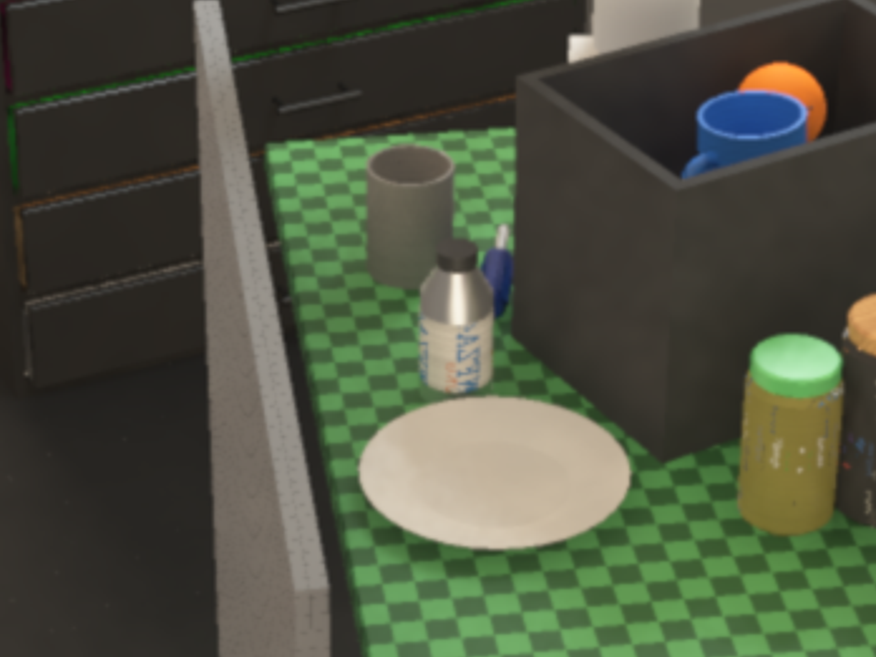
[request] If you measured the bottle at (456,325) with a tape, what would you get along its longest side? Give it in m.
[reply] approximately 0.12 m
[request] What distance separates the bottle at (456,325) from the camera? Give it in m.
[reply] approximately 2.1 m
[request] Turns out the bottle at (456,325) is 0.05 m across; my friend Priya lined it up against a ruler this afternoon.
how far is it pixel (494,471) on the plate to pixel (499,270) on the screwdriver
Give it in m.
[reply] approximately 0.24 m
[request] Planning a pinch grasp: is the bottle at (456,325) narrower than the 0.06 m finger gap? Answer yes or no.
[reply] yes
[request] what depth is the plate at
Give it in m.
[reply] approximately 2.03 m
